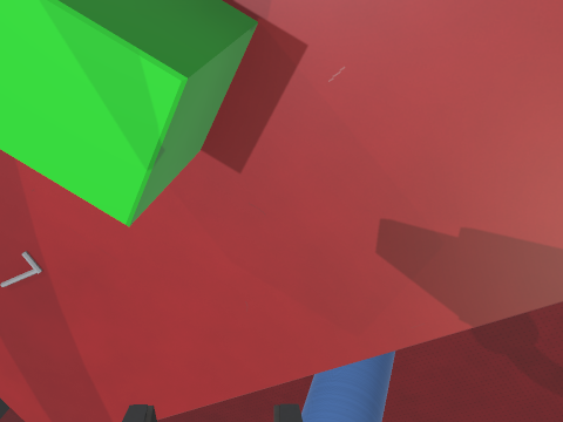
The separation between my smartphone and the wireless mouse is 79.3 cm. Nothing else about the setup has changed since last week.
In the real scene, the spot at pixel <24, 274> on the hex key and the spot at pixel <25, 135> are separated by 15.8 cm, point to point.
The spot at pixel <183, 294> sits 28.9 cm from the camera.
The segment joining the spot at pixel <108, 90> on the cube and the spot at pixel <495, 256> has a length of 15.4 cm.
